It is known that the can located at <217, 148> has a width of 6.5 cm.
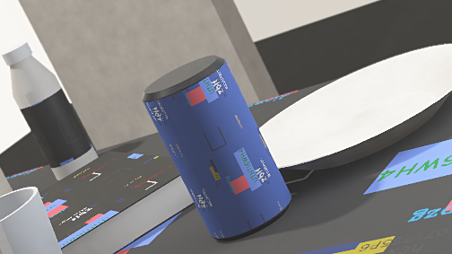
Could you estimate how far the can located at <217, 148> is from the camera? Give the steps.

Physical span = 6.5 cm (from the question)
Edge pixels: (177, 169), (258, 129)
Span in pixels = √((258 - 177)² + (169 - 129)²) = 90 px
Focal length ≈ 1320 px
Depth = focal length · physical span / span in pixels = 1320 · 6.5 / 90 = 95.3 cm
